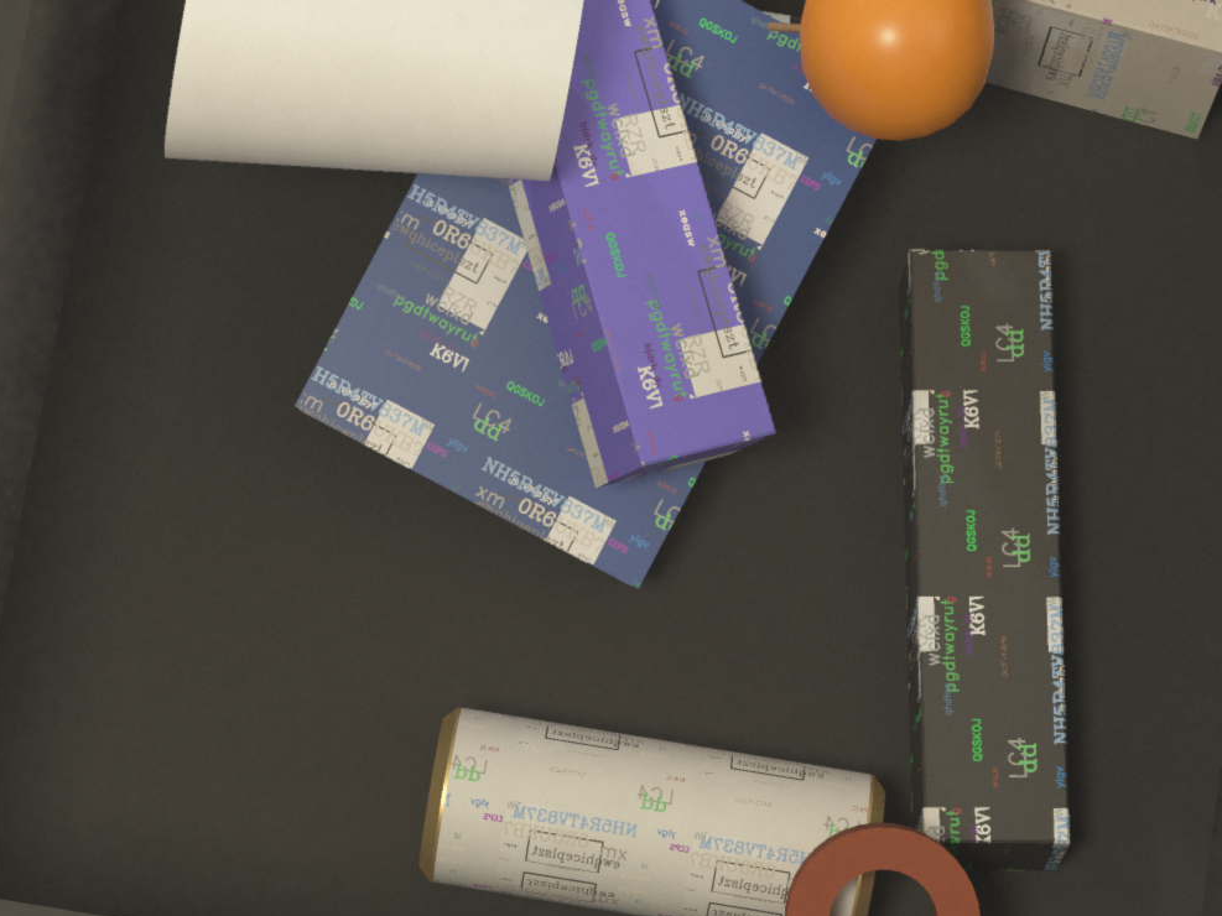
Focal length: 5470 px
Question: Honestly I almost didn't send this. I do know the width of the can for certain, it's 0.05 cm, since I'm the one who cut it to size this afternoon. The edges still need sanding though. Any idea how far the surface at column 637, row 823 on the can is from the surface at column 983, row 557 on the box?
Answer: 0.14 m

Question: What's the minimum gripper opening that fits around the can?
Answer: It looks closer to 0.05 m, so I'd double-check that 0.05 cm.

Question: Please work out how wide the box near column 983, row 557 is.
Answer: 0.05 m

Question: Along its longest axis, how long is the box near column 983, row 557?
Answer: 0.19 m

